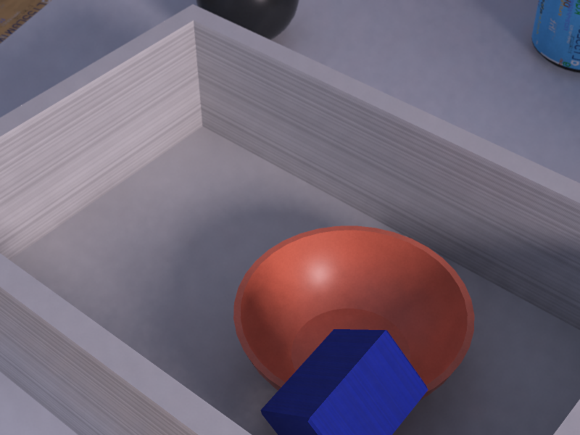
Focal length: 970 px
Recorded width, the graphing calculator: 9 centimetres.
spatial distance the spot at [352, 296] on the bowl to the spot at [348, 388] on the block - 12.2 centimetres.
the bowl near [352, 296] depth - 46.3 centimetres.
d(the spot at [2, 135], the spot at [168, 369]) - 13.3 centimetres.
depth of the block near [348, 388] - 34.4 centimetres.
